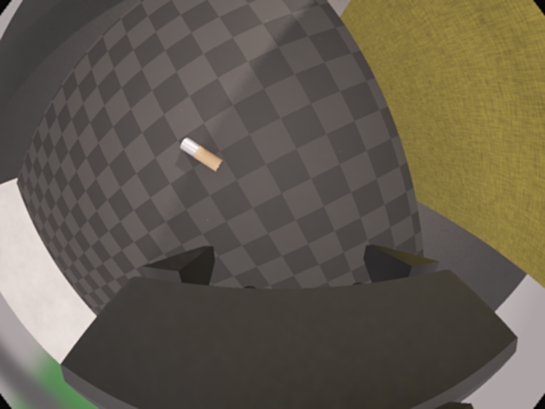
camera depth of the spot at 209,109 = 207 mm
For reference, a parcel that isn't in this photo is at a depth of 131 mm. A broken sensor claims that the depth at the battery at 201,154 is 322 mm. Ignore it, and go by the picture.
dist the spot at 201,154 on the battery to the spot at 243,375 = 213 mm
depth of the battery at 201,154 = 210 mm
